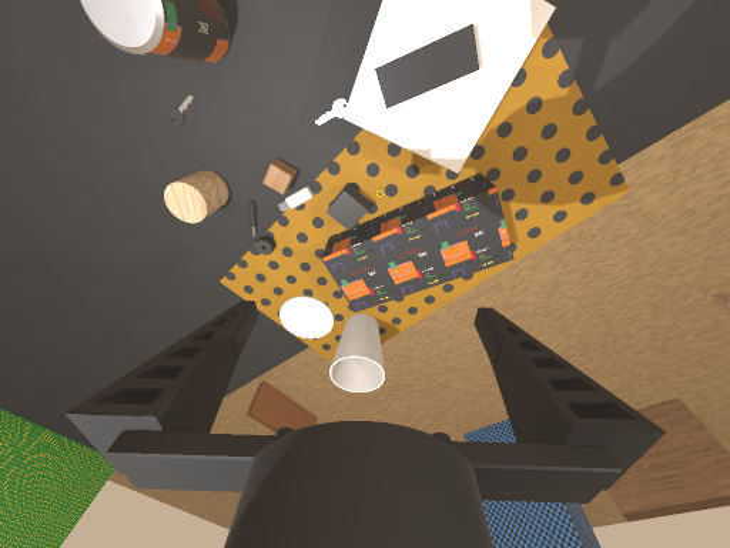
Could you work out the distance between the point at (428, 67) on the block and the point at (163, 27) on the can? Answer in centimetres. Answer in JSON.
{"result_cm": 21.9}
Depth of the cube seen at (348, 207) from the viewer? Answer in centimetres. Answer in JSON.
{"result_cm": 38.4}
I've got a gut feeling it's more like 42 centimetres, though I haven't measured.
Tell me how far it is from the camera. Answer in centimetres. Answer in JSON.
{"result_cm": 38.4}
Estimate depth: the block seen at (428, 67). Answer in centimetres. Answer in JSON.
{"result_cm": 24.8}
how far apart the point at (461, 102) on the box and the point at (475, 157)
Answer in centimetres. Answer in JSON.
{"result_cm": 11.1}
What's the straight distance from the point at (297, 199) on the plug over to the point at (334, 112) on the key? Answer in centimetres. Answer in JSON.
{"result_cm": 12.2}
